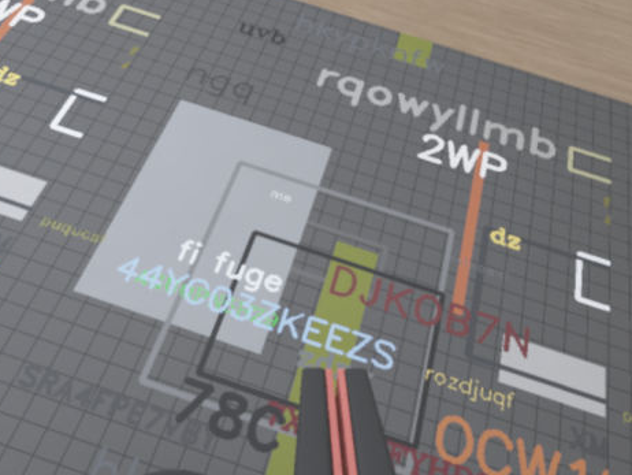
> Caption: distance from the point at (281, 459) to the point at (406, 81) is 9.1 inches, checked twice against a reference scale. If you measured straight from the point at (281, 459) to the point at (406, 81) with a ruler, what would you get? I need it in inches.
Using the given value, 9.1 inches.
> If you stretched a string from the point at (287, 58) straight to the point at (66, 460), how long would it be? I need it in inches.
9.7 inches
